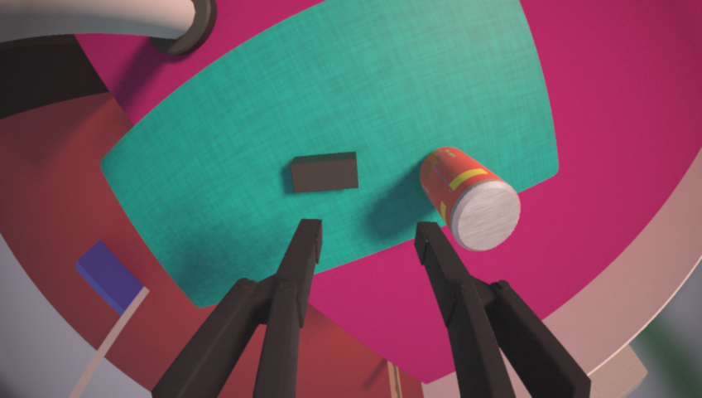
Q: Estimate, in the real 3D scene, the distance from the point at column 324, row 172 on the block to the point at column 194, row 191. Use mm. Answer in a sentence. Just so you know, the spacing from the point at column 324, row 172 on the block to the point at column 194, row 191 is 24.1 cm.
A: I get 241 millimeters.
